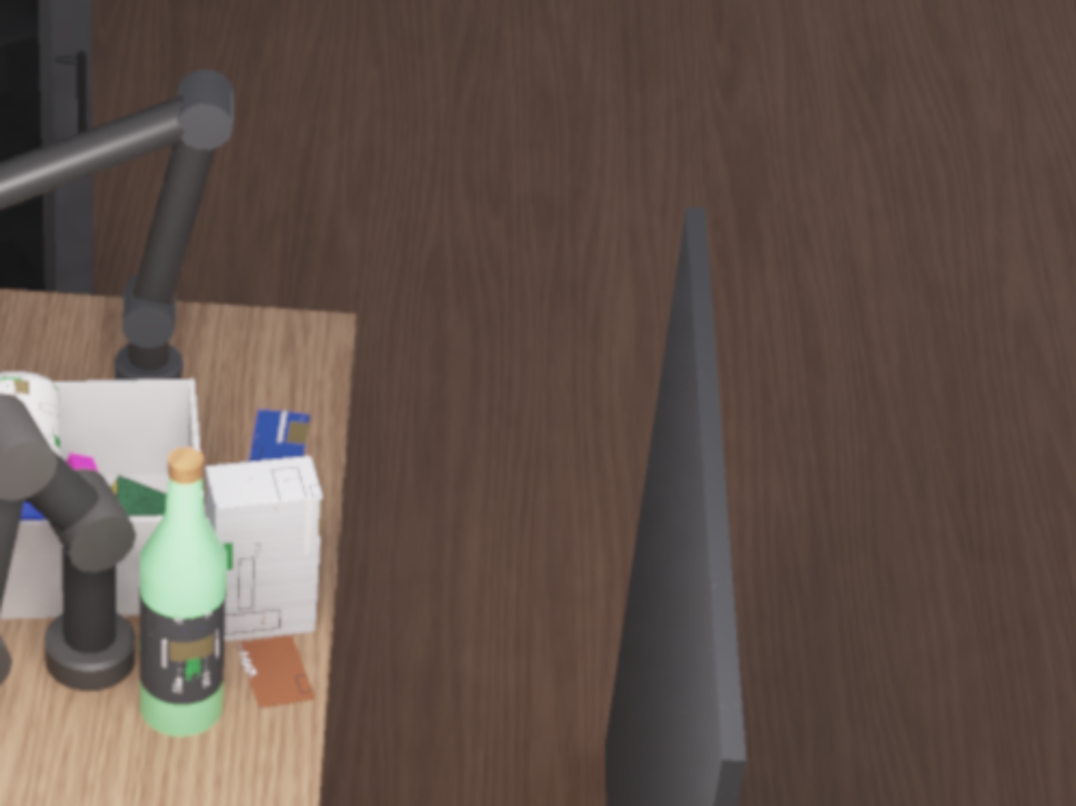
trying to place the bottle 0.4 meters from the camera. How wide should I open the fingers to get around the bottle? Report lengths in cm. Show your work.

Depth ≈ 256.3 cm
Edge pixels: (141, 592), (225, 592)
Apparent size = 225 - 141 = 84 px
Focal length ≈ 2940 px
Real size = depth * apparent size / focal length = 256.3 * 84 / 2940 = 7.3 cm
